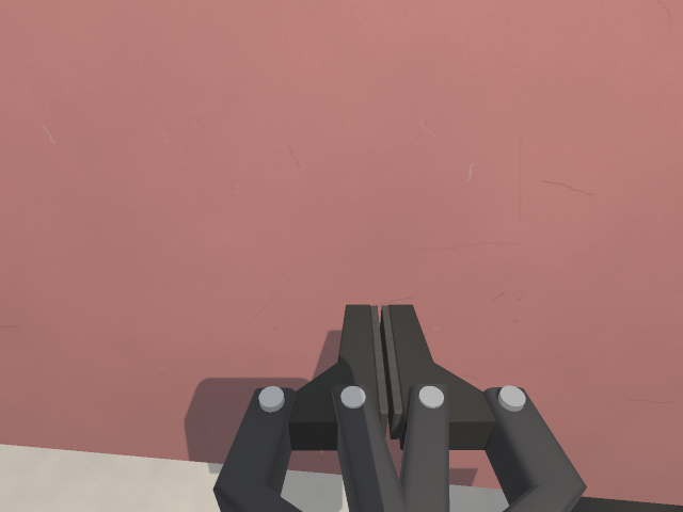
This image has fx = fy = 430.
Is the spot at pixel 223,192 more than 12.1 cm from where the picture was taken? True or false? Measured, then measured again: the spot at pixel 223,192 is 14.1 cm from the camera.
True.
